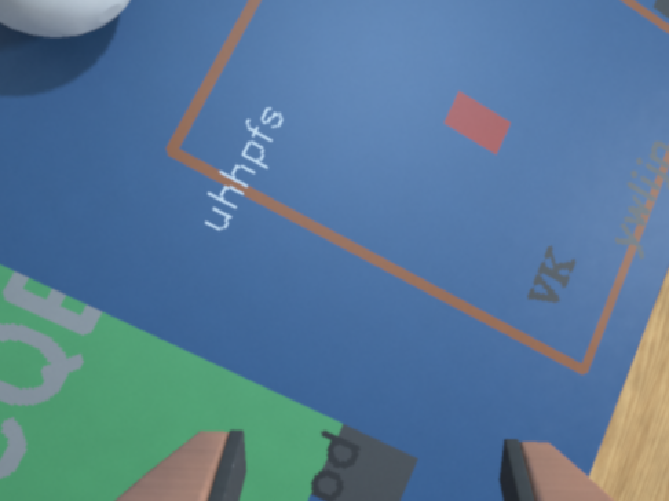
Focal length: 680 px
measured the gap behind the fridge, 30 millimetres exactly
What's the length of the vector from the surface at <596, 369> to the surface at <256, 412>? approx. 108 millimetres
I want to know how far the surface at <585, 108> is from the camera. approx. 217 millimetres
